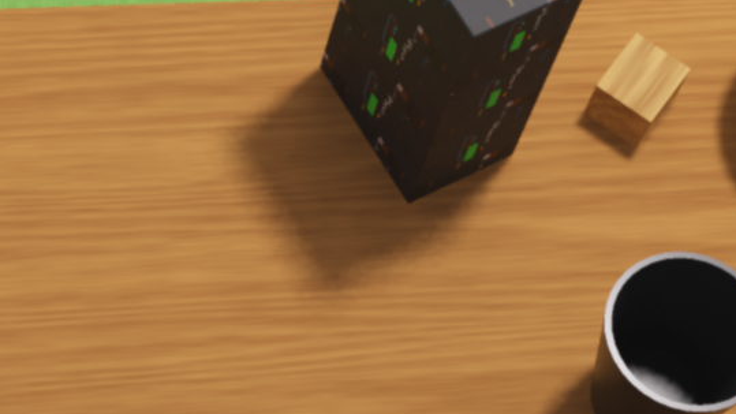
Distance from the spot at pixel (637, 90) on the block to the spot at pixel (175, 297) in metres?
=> approx 0.27 metres
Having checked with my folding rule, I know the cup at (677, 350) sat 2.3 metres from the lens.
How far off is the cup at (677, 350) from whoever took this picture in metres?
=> The stated value is 2.3 metres.
